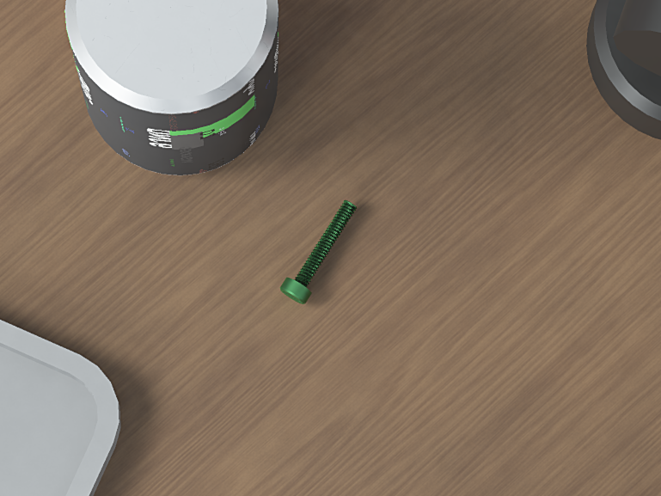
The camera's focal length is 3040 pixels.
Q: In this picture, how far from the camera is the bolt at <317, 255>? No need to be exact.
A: 114 centimetres.
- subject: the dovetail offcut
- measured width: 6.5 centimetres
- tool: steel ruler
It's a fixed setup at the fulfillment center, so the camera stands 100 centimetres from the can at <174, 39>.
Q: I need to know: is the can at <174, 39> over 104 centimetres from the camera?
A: No.
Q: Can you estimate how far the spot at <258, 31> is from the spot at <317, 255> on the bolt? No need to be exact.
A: 11 centimetres.
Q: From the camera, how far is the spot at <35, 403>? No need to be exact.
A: 108 centimetres.
